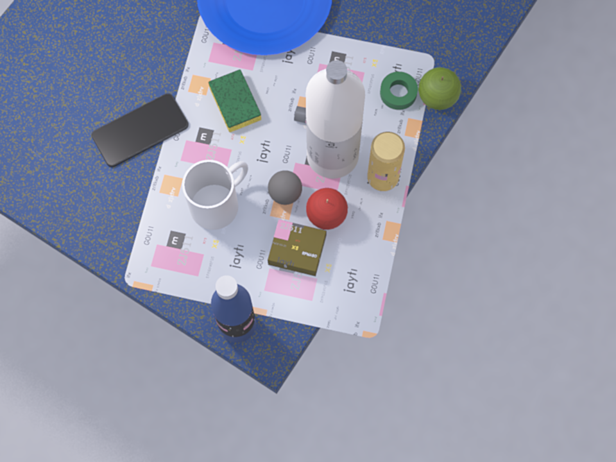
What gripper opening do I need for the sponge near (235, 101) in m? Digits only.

0.06

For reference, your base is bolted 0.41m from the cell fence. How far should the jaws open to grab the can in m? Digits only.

0.05

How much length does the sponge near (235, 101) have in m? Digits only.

0.1

